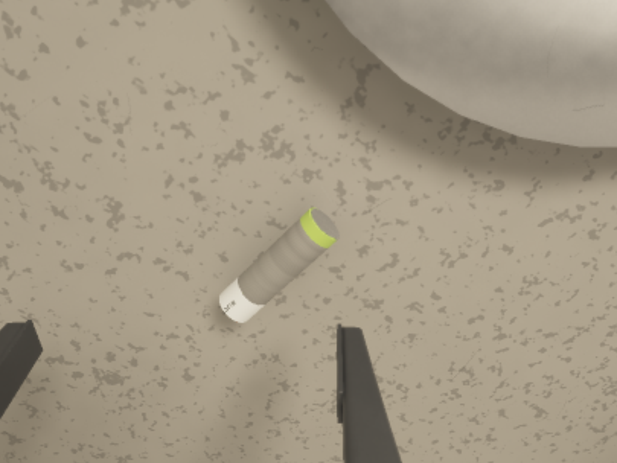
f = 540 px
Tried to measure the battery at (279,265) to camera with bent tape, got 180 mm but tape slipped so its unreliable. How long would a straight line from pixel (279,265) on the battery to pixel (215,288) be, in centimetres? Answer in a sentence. Going straight from pixel (279,265) on the battery to pixel (215,288) covers 3.6 centimeters.
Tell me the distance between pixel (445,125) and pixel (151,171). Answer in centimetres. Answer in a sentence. A string stretched from pixel (445,125) to pixel (151,171) would measure 9.8 centimeters.
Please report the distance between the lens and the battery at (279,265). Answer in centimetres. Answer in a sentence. The range from the camera to the battery at (279,265) is 18.4 centimeters.
